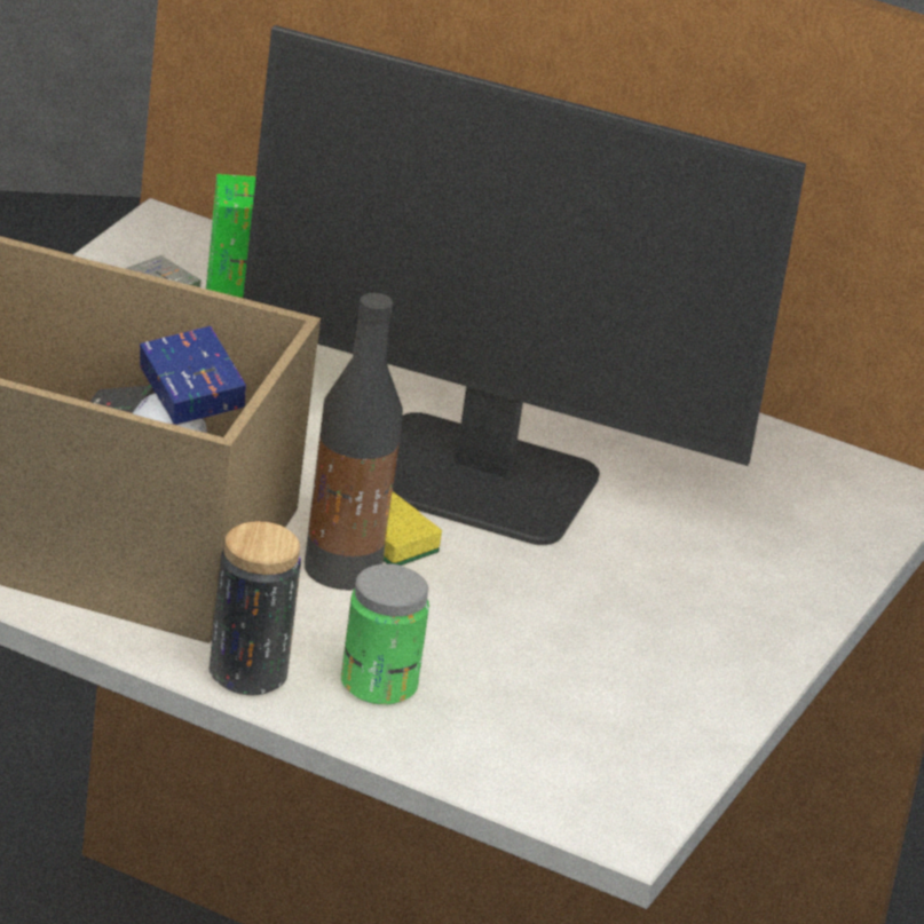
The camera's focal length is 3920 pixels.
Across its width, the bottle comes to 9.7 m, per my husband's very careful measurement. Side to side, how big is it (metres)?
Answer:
9.7 m can't be right. It looks like about 0.07 m.
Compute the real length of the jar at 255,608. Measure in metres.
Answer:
about 0.16 m
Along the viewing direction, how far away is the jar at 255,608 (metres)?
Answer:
about 3.56 m
